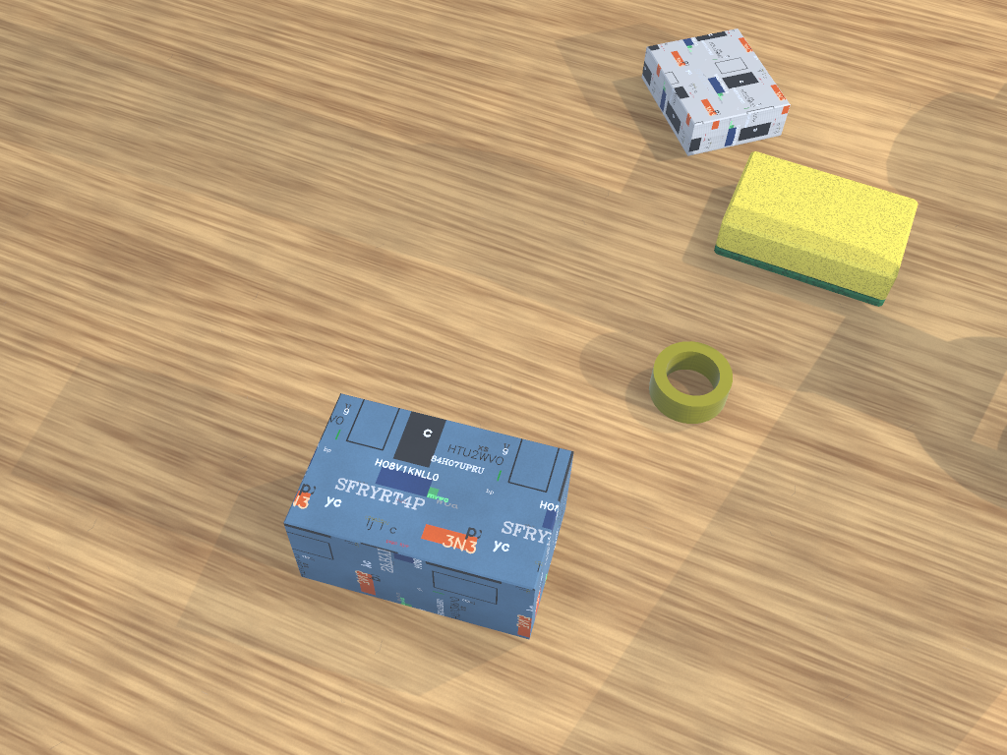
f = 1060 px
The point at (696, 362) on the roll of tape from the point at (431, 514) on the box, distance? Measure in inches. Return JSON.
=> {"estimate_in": 8.4}
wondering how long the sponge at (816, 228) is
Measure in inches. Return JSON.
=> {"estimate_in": 4.4}
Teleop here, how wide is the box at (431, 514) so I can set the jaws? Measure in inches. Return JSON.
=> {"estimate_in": 5.1}
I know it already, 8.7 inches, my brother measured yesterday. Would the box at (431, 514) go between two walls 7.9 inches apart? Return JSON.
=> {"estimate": false}
